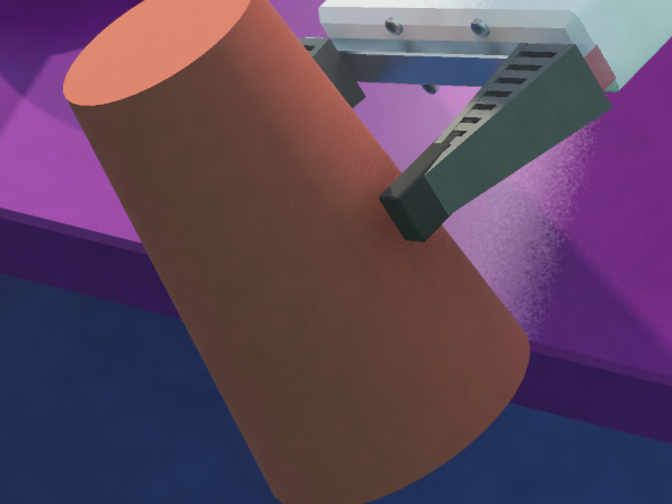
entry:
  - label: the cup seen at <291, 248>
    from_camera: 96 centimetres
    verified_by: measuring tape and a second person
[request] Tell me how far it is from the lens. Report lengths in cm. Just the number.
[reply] 96
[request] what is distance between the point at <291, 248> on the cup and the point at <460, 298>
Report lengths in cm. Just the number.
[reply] 4.8
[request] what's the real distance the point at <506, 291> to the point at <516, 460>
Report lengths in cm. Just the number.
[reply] 85.3
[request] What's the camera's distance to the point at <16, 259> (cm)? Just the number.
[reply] 119.8
